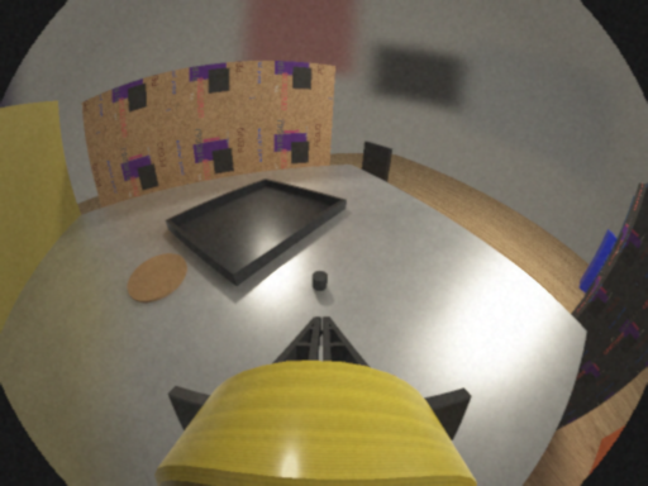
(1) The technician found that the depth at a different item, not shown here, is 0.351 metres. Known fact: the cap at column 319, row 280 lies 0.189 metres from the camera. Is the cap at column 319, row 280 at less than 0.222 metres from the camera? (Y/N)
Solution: Y.
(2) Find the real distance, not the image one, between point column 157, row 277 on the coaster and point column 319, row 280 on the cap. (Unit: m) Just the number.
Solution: 0.174
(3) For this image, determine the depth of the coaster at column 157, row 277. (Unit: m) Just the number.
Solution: 0.185
